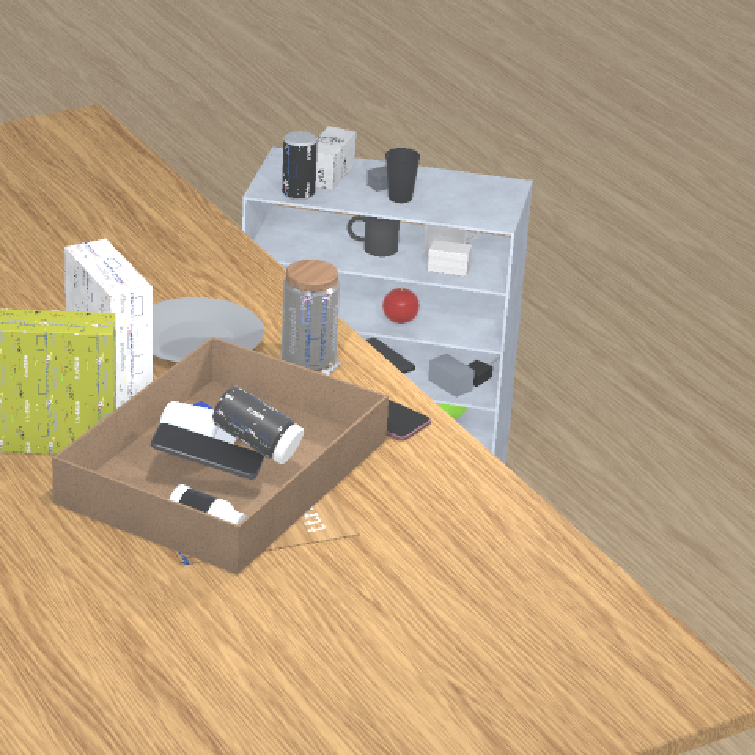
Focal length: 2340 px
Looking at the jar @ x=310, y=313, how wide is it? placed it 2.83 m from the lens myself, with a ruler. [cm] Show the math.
Distance = 283.0 cm (given)
Edge pixels: (283, 313), (337, 316)
Apparent size = √((337 - 283)² + (316 - 313)²) = 54 px
Physical size = distance × apparent size / focal length = 283.0 × 54 / 2340 = 6.5 cm
